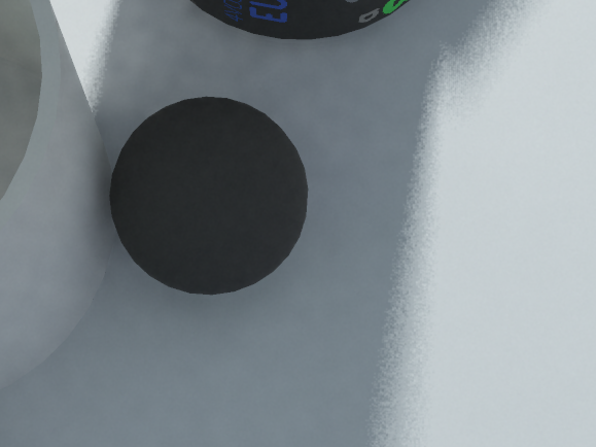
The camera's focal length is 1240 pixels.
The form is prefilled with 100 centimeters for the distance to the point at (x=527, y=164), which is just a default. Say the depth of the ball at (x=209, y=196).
23 centimeters
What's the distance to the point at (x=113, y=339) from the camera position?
26.2 centimeters
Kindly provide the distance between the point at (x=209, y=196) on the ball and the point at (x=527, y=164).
8.1 centimeters
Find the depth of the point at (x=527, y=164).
27.5 centimeters
